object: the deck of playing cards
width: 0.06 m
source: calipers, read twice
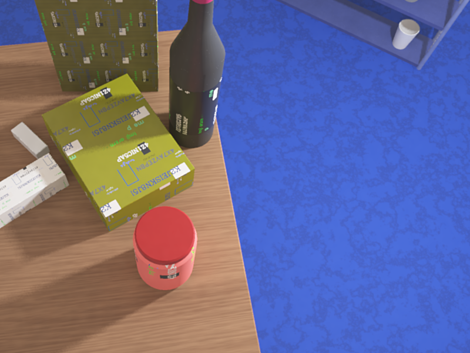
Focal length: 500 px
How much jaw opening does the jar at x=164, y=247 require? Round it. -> Around 0.08 m
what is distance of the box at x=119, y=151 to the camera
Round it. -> Around 0.77 m
